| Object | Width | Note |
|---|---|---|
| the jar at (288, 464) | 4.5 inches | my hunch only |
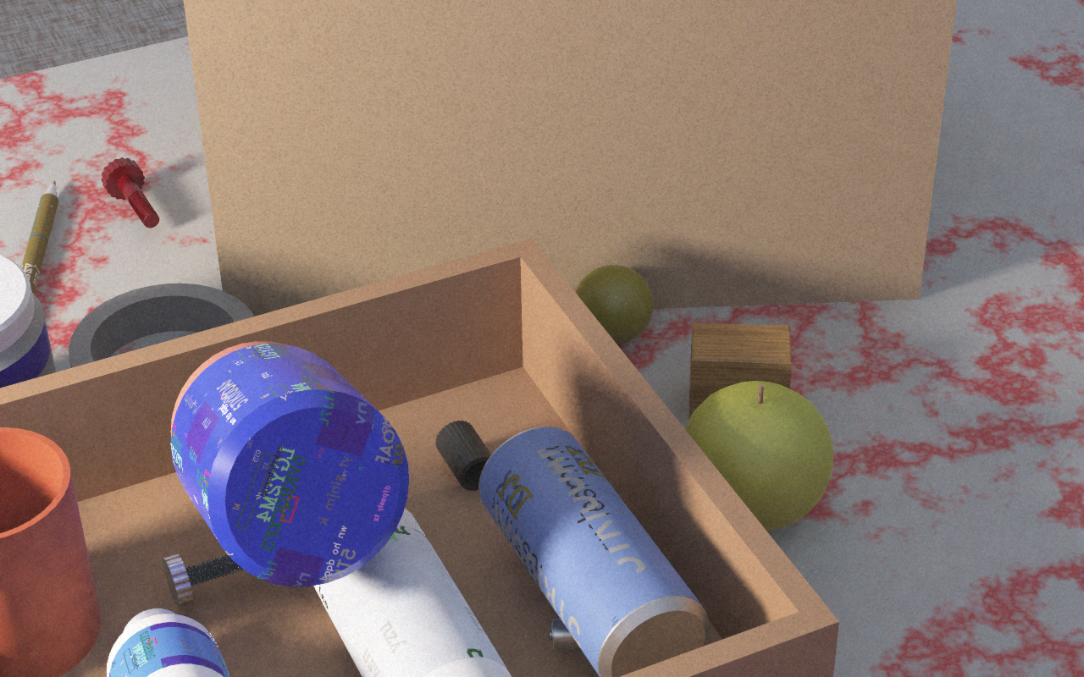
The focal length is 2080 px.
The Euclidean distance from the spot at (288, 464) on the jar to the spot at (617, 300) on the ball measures 11.3 inches.
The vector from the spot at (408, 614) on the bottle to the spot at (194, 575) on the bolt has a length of 5.1 inches.
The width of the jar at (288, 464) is 3.2 inches.
